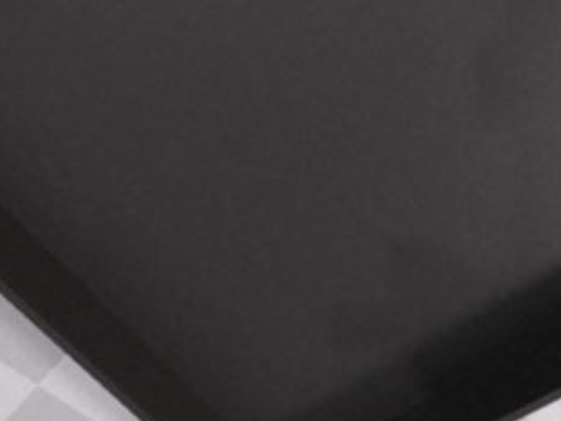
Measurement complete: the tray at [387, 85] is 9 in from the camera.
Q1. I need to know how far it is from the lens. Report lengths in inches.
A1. 9

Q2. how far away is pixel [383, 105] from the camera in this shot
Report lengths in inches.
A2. 9

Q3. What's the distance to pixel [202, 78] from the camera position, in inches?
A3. 9

